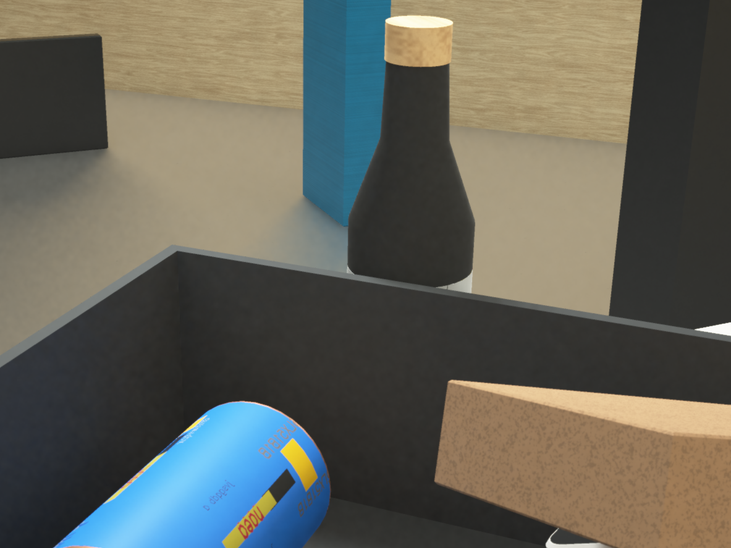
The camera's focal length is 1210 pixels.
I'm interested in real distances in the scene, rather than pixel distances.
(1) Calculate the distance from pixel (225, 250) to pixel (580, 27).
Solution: 150.1 centimeters
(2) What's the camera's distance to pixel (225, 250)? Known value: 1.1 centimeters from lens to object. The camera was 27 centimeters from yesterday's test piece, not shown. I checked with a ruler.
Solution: That 1.1 centimeters doesn't fit this picture. I'd estimate 286.9 centimeters.
